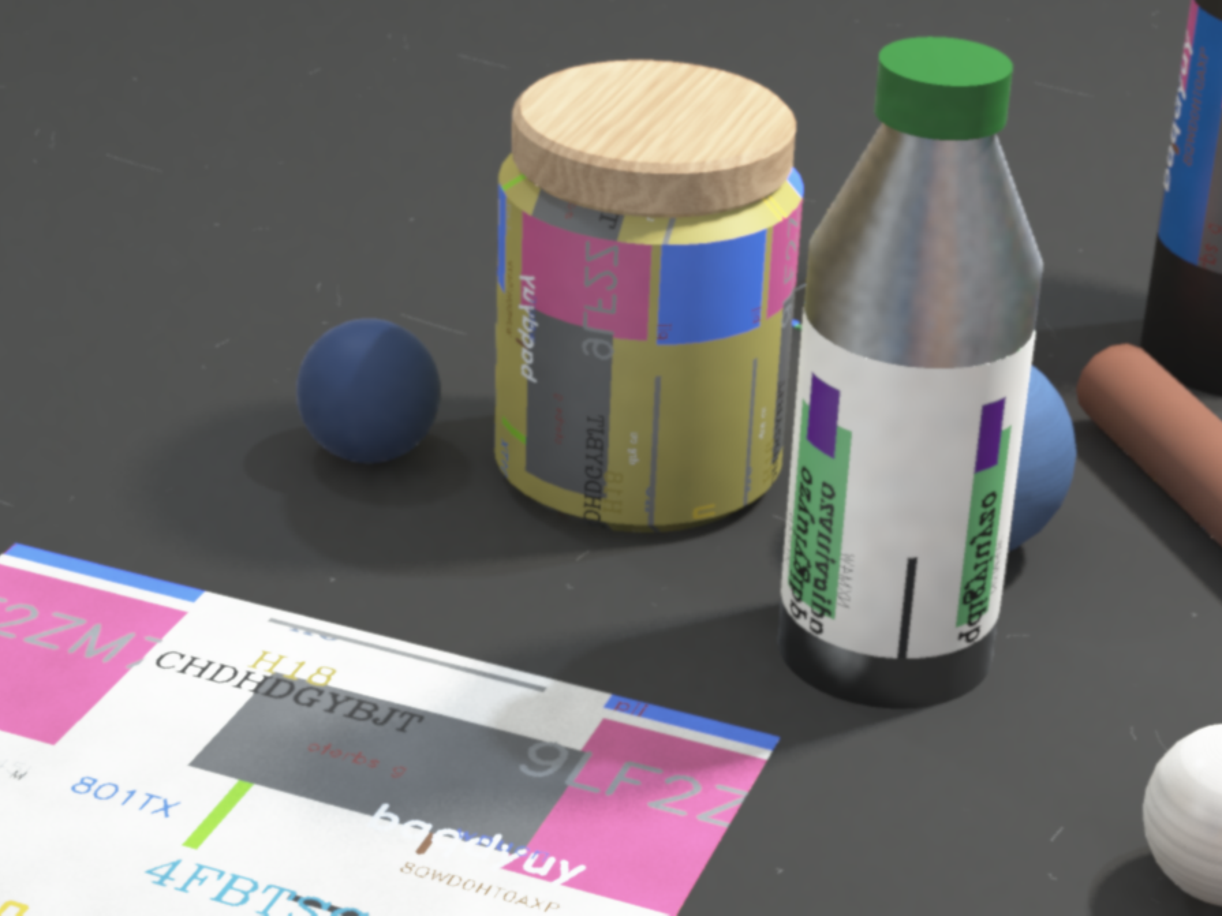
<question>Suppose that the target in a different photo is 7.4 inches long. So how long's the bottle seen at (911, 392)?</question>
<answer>6.4 inches.</answer>
